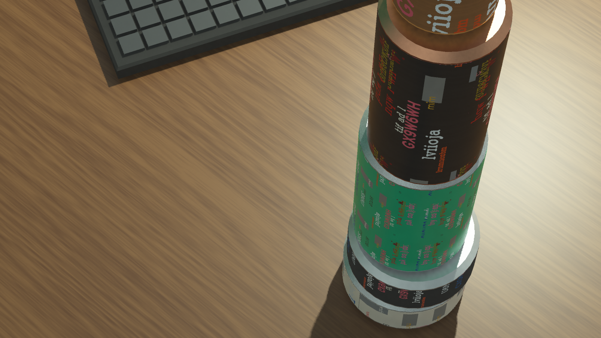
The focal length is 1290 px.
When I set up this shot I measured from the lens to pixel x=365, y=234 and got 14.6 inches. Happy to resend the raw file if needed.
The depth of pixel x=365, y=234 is 14.6 inches.
